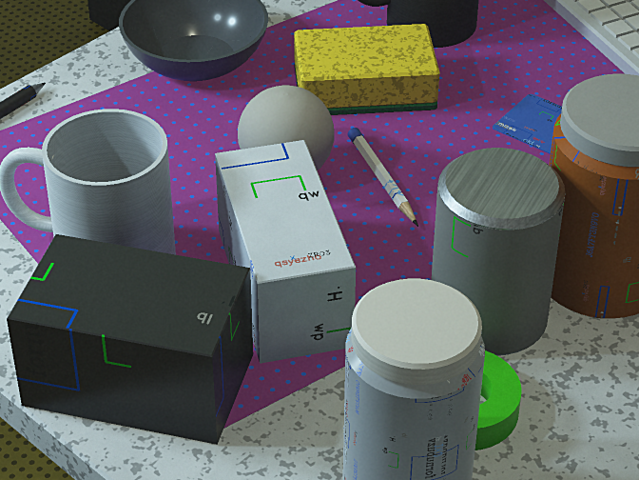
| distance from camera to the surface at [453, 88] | 116.9 centimeters. |
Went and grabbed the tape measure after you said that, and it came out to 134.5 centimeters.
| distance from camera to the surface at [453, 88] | 134.5 centimeters. |
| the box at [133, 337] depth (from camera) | 99.2 centimeters. |
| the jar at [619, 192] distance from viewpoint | 104.4 centimeters. |
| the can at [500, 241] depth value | 102.4 centimeters. |
